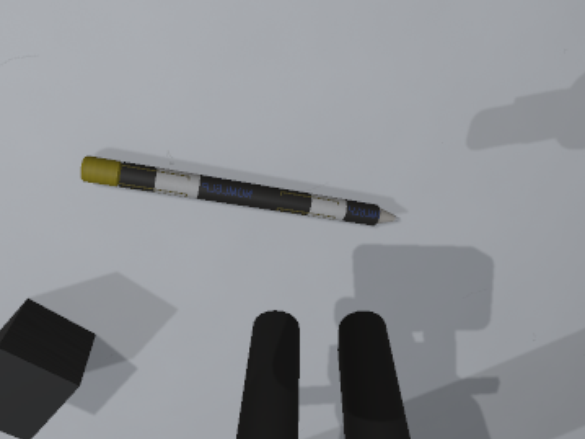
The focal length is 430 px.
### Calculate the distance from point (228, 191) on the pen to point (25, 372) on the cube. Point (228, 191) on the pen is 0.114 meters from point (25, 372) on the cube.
0.114 meters.

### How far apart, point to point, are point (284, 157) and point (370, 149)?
0.045 meters.

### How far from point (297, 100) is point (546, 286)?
0.211 meters.

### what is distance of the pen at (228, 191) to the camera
0.198 meters.

